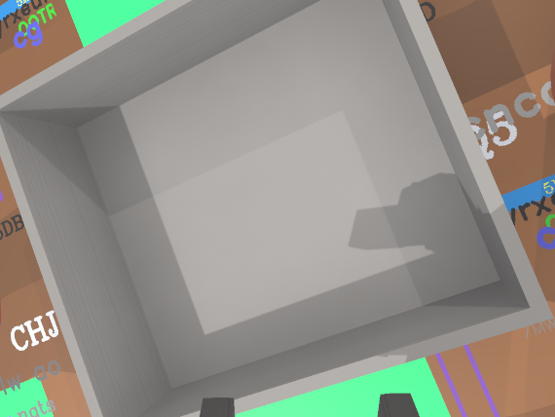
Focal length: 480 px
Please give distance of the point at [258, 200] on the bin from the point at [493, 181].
About 99 millimetres apart.
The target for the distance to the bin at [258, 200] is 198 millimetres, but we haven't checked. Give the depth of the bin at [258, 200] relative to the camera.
It's roughly 209 millimetres from the lens.
